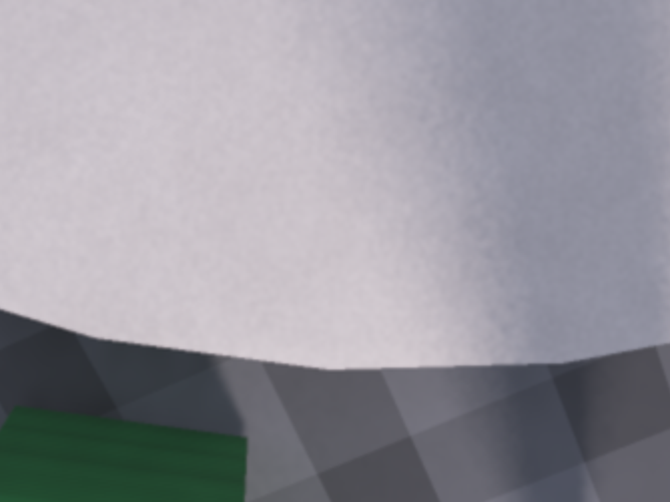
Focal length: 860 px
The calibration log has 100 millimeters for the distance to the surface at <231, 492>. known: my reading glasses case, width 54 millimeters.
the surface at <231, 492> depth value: 100 millimeters
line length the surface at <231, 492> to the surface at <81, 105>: 47 millimeters
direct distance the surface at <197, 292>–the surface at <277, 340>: 10 millimeters
